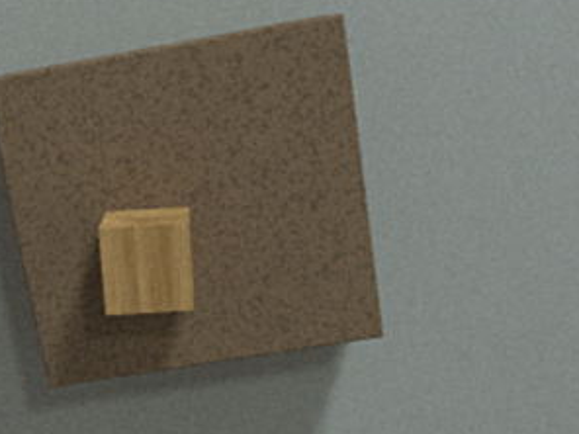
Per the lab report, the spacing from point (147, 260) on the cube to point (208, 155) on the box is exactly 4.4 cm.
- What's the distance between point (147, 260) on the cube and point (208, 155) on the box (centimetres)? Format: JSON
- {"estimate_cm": 4.4}
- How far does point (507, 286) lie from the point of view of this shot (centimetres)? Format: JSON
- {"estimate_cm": 38.3}
